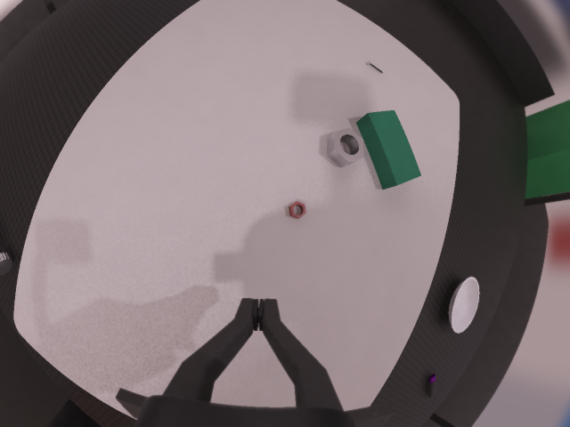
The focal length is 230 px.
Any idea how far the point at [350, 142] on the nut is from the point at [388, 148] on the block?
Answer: Approximately 40 millimetres
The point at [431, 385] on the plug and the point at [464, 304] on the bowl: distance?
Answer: Approximately 135 millimetres
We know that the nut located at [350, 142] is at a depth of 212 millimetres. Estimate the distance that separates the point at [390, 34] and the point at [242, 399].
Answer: Approximately 554 millimetres
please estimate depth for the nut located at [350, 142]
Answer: 212 millimetres
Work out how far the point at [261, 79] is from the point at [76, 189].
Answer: Approximately 212 millimetres
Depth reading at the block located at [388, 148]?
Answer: Approximately 204 millimetres
